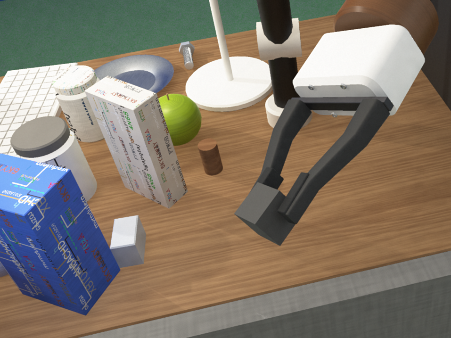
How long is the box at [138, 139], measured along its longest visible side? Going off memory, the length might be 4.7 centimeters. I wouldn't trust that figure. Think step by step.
Depth ≈ 70.7 cm
Edge pixels: (114, 78), (169, 207)
Size in the image = √((169 − 114)² + (207 − 78)²) = 140 px
Focal length ≈ 560 px
Physical size = depth × size in the image ÷ focal length = 70.7 × 140 ÷ 560 = 17.7 cm
